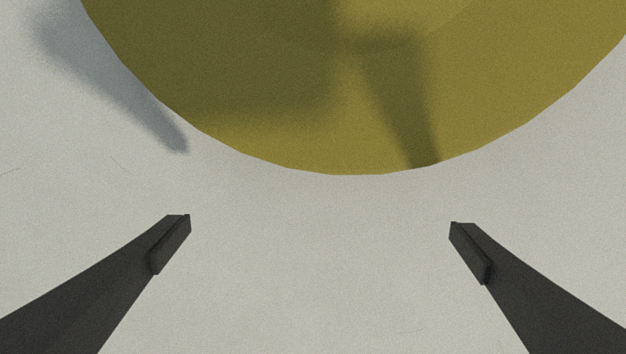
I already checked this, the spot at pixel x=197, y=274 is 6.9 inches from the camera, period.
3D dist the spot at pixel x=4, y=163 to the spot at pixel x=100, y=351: 4.2 inches
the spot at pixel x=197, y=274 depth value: 6.9 inches
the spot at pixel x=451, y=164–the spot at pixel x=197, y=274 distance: 5.1 inches
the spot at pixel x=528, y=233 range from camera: 6.2 inches
